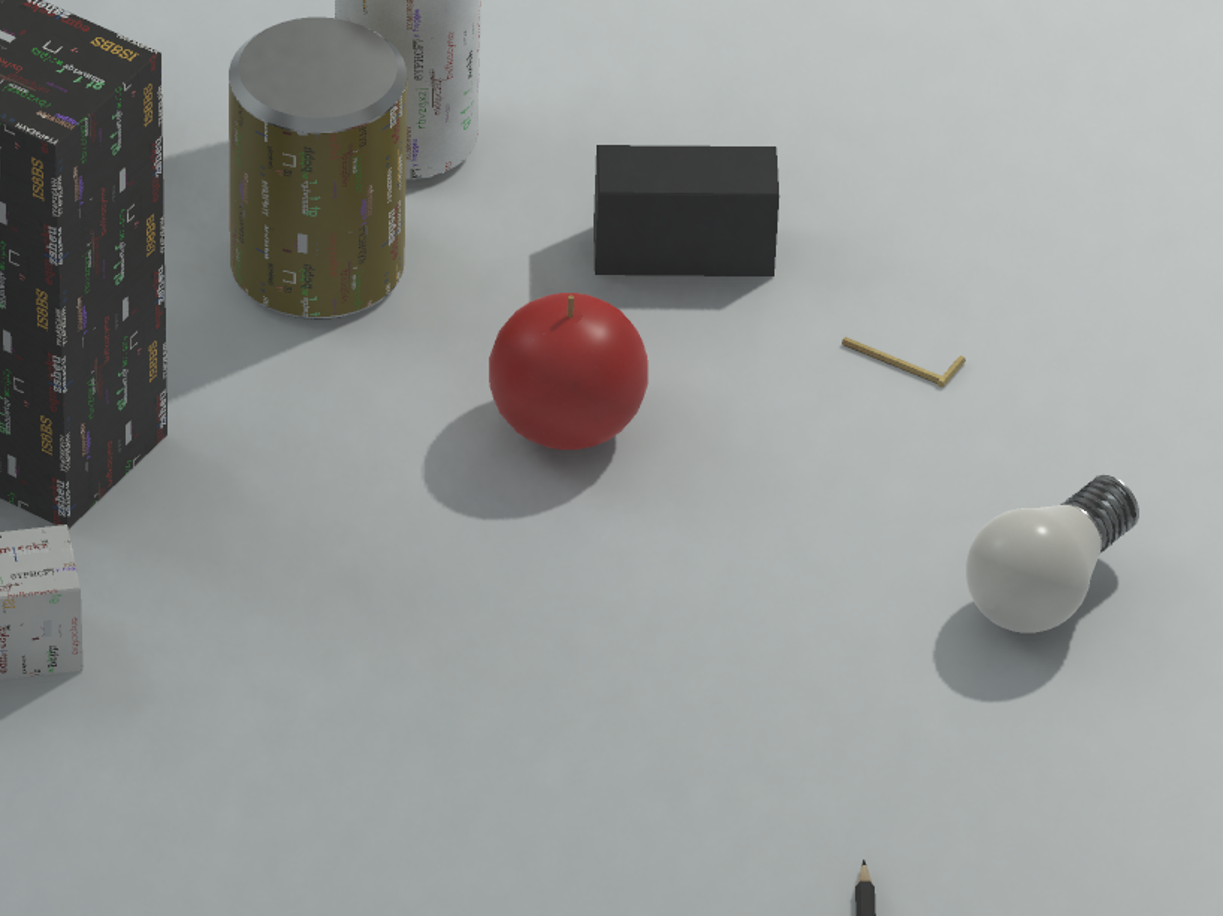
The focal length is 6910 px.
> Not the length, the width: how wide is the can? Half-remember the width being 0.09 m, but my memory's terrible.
Width-wise, the can comes in at 0.07 m.
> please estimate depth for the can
The z-distance from the camera to the can is 2.85 m.
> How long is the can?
The overall length of the can works out to 0.13 m.
